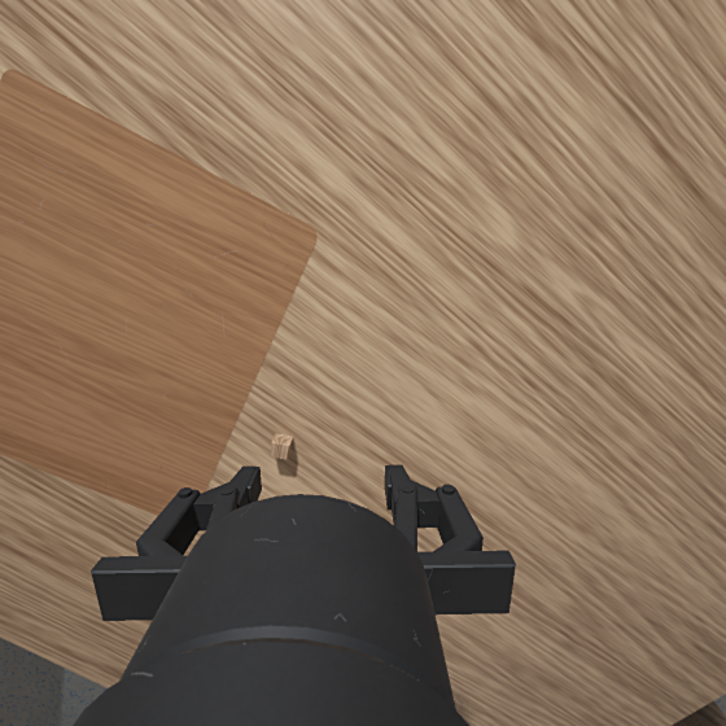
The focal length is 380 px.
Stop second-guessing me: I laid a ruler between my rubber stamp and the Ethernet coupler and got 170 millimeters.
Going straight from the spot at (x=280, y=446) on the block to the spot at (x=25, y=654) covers 2045 millimeters.
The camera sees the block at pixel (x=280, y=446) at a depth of 374 millimeters.
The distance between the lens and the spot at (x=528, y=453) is 392 millimeters.
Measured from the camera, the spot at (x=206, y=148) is 306 millimeters away.
